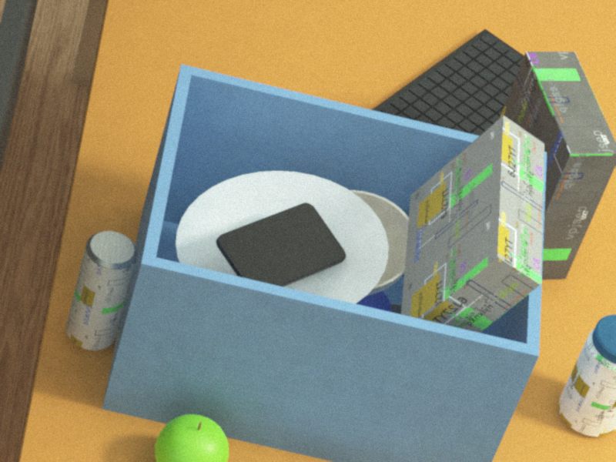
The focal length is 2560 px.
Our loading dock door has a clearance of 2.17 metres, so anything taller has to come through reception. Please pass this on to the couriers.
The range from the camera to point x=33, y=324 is 3.73 metres.
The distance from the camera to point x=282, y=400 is 2.59 metres.
